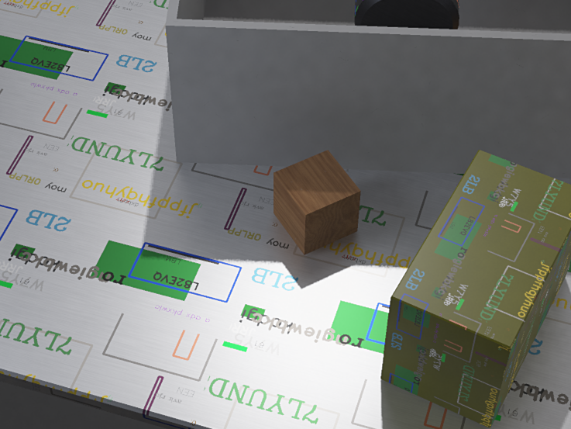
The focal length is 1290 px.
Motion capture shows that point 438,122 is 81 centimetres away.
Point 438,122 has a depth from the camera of 81 centimetres.
